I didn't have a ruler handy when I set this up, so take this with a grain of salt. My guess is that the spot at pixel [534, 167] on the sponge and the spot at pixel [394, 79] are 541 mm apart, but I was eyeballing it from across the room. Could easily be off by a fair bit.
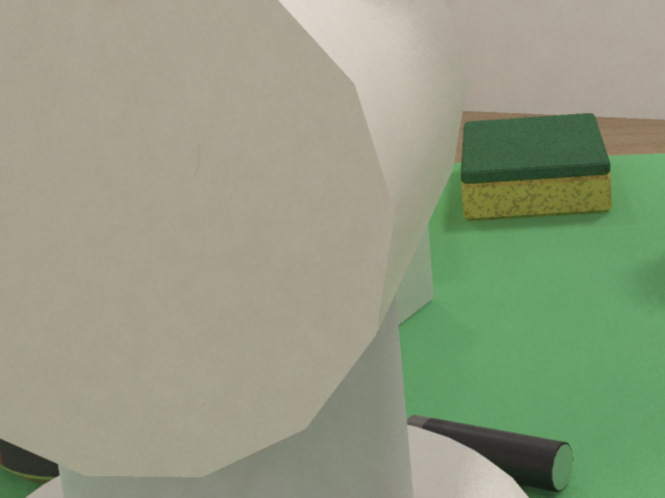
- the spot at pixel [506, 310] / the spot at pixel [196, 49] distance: 326 mm.
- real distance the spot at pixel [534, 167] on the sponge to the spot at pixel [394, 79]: 395 mm.
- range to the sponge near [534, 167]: 648 mm.
